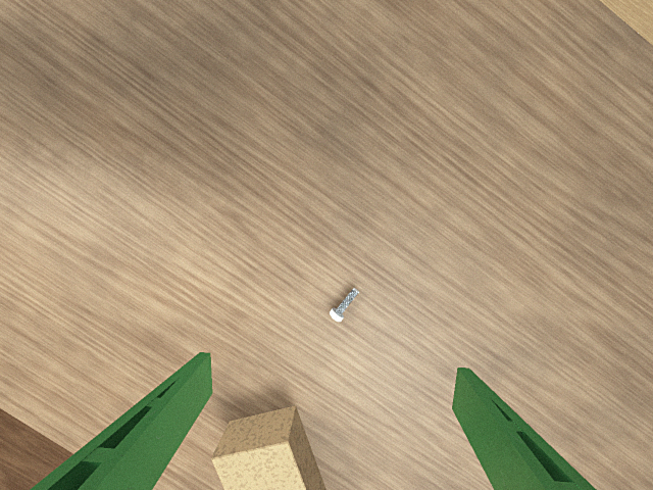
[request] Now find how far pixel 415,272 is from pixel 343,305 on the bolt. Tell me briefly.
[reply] Straight-line distance, pixel 343,305 on the bolt to pixel 415,272: 63 mm.
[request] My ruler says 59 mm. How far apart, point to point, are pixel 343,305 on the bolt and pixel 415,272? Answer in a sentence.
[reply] From pixel 343,305 on the bolt to pixel 415,272 it is 59 mm.
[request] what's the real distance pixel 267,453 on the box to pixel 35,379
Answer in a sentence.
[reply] Taking depth into account, pixel 267,453 on the box and pixel 35,379 are 216 mm apart.
